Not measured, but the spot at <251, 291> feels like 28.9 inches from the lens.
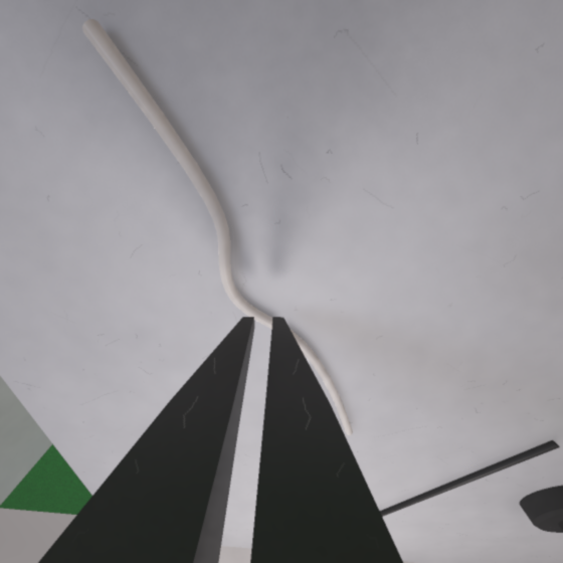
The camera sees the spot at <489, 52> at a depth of 3 inches.
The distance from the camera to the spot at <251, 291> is 5.1 inches.
